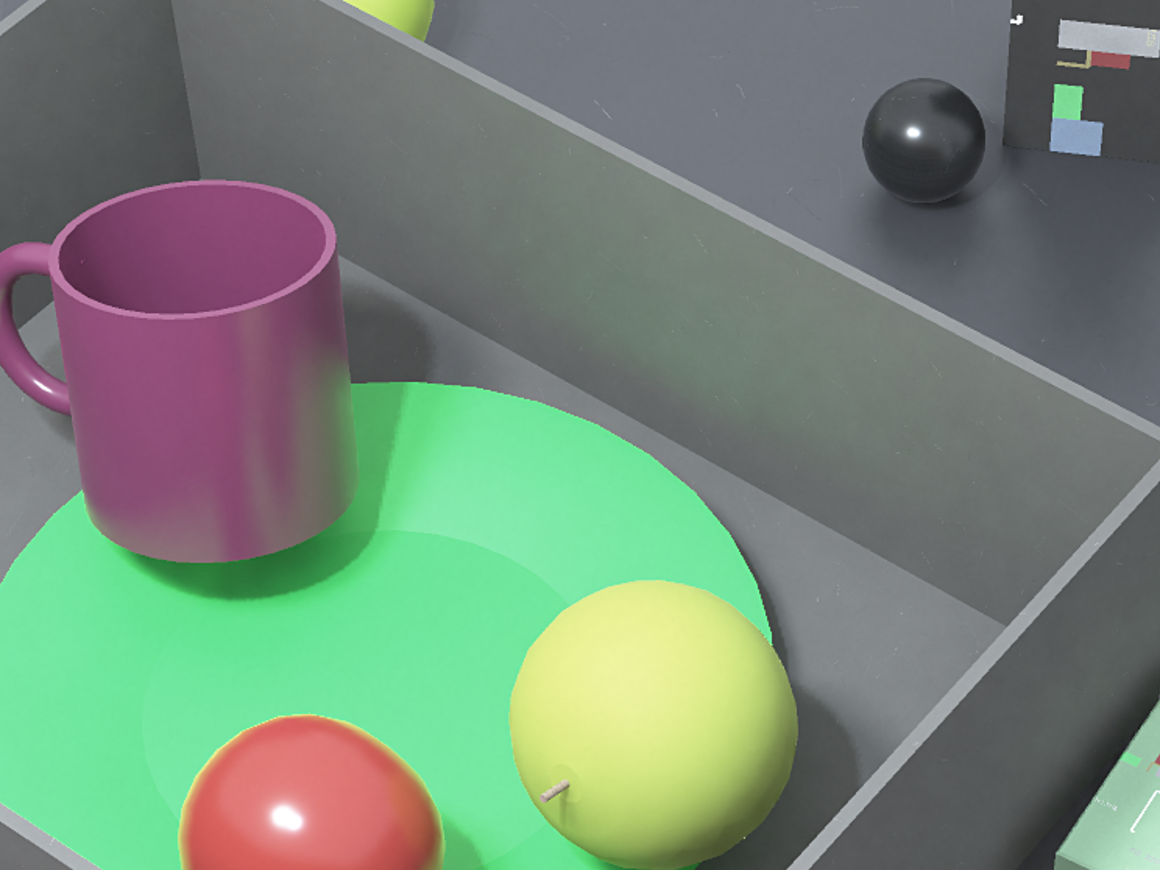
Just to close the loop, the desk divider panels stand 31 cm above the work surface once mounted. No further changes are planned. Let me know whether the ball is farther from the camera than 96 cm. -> Yes
